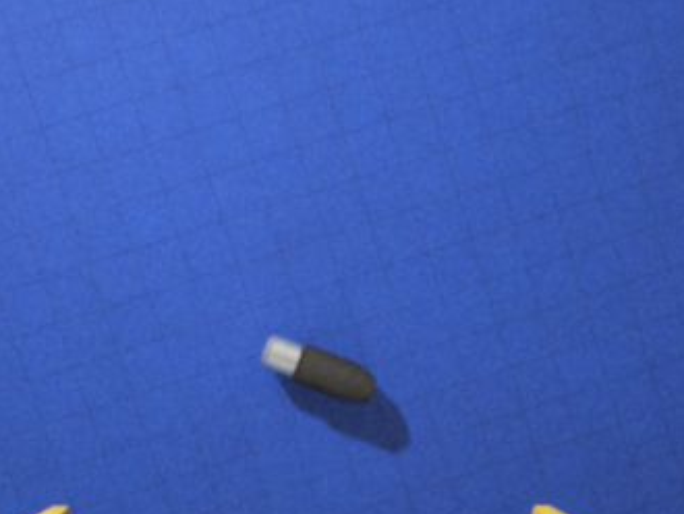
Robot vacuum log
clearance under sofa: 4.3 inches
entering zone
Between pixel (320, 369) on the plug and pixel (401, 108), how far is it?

4 inches

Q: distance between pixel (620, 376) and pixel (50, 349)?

8.6 inches

